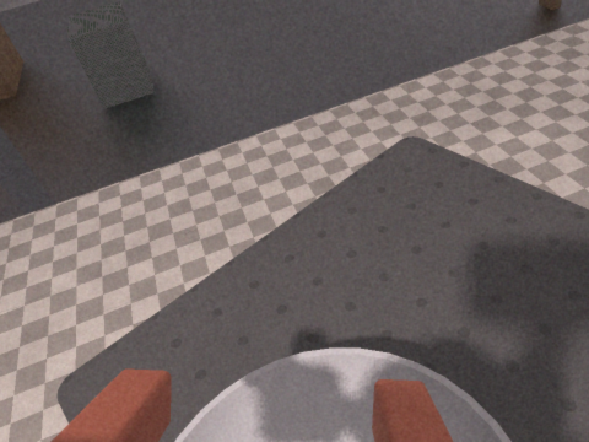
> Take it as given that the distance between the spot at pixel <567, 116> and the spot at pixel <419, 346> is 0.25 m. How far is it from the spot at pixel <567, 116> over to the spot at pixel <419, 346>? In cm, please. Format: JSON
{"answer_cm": 25}
